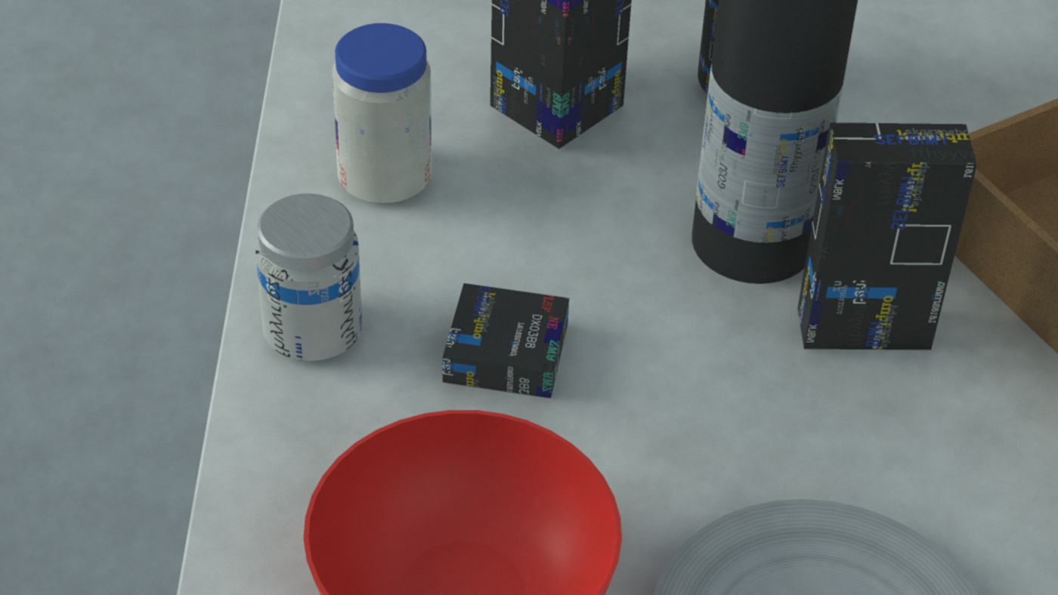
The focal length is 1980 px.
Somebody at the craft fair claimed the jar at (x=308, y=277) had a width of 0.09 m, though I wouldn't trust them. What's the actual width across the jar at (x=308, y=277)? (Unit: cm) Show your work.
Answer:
Distance ≈ 128.5 cm
Endpoints: (258, 279), (359, 274)
Apparent span = √((359 − 258)² + (279 − 274)²) = 101 px
Actual span = distance × apparent span / focal length = 128.5 × 101 / 1980 = 6.6 cm
